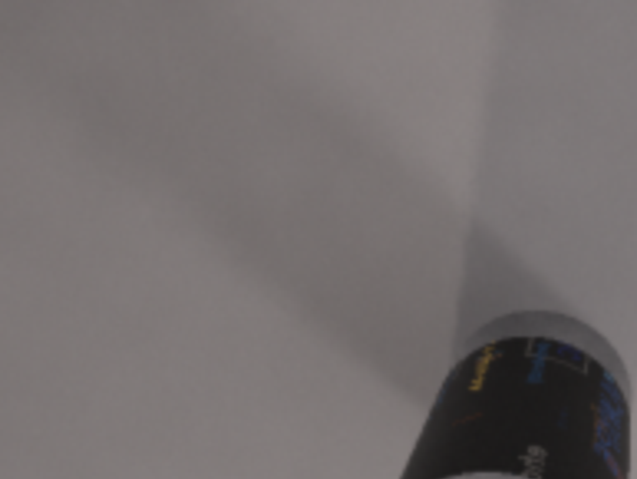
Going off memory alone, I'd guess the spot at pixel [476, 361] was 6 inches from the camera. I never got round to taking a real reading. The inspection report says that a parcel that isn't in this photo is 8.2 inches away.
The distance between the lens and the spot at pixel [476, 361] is 8 inches.
